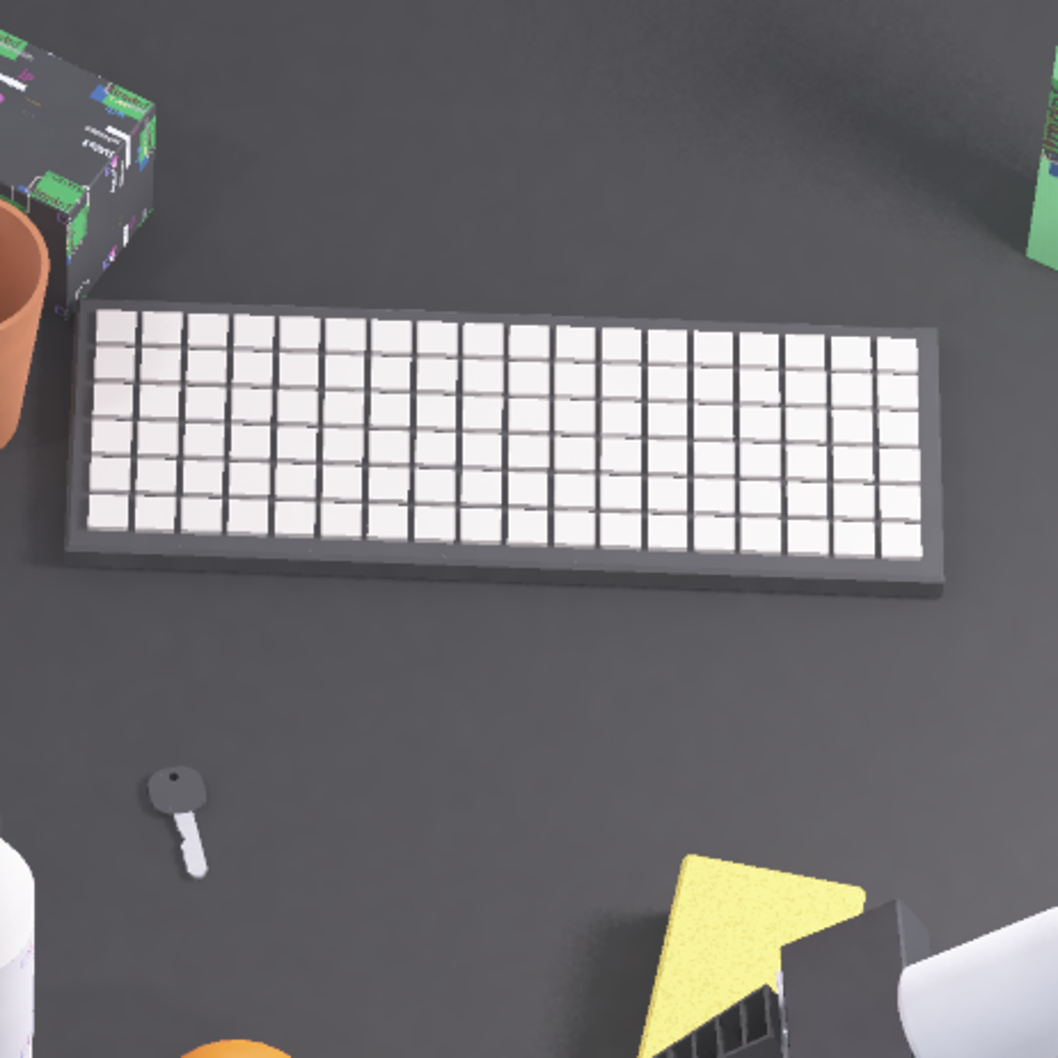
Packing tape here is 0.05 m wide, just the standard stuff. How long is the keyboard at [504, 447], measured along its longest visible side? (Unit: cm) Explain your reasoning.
Depth ≈ 391.2 cm
Endpoints: (70, 432), (940, 463)
Span in the image = sqrt((940 - 70)^2 + (463 - 432)^2) = 871 px
Focal length ≈ 9530 px
Physical span = depth * span in the image / focal length = 391.2 * 871 / 9530 = 35.8 cm
